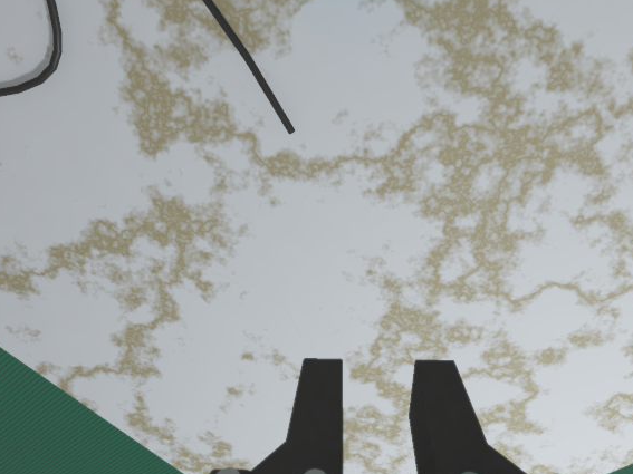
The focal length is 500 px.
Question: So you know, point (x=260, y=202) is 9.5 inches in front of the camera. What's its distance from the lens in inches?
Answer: It's 9.5 inches.

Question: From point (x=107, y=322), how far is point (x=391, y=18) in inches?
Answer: I get 8.6 inches.

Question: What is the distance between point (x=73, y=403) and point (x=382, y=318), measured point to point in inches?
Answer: I get 40.5 inches.

